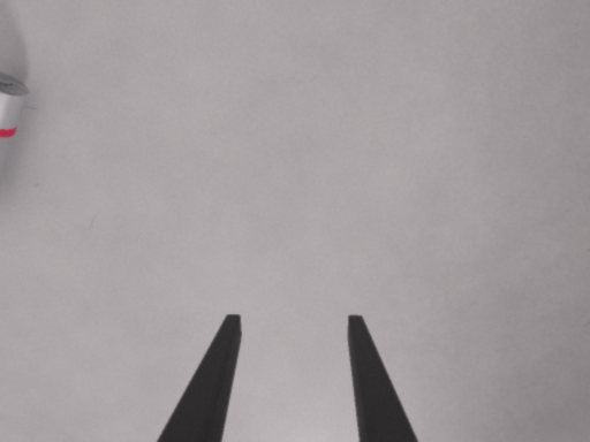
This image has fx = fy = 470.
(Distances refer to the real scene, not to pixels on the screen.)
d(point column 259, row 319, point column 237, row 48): 94 millimetres
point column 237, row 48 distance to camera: 134 millimetres
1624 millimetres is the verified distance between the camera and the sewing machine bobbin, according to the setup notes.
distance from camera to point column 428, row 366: 176 millimetres
